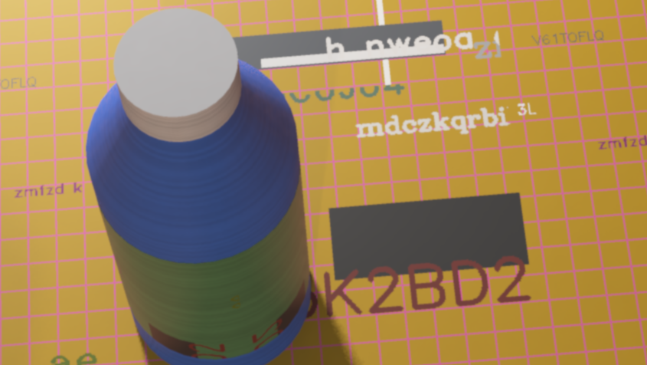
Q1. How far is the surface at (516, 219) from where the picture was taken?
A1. 61.1 centimeters

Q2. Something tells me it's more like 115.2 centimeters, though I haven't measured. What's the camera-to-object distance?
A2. 61.1 centimeters

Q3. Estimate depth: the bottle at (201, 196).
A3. 49.4 centimeters

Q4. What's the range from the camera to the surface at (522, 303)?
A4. 59.9 centimeters

